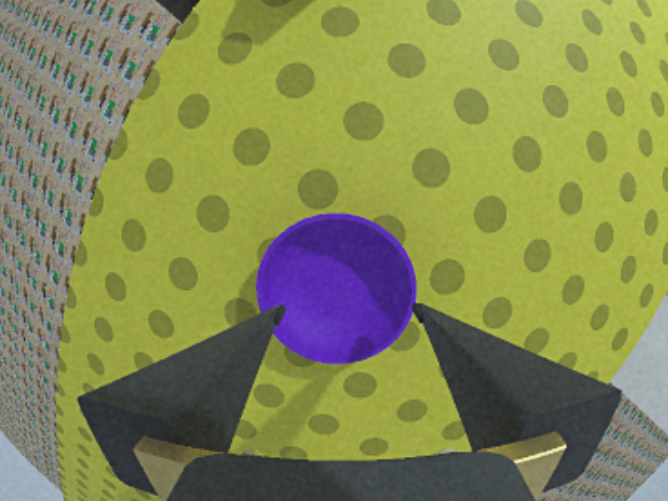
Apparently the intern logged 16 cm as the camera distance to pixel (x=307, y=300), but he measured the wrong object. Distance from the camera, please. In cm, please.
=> 21 cm.
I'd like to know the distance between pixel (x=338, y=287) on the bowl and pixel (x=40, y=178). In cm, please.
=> 189 cm or so.
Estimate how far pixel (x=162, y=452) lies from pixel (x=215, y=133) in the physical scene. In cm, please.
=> That's roughly 19 cm.
